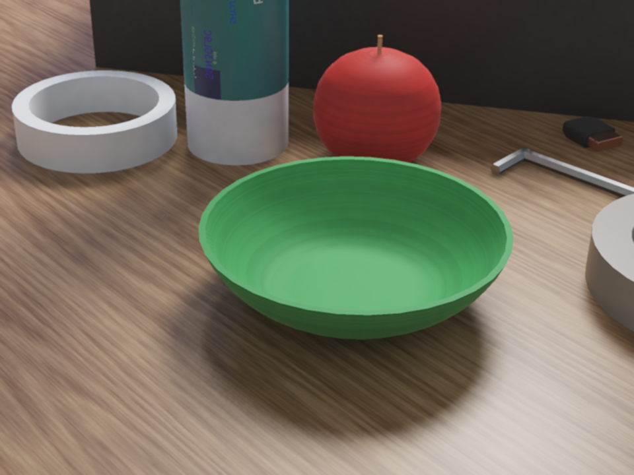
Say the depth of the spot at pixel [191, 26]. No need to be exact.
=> 59 centimeters.
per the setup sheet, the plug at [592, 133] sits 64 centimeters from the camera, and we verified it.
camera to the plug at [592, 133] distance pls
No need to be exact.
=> 64 centimeters.
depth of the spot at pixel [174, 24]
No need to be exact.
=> 71 centimeters.
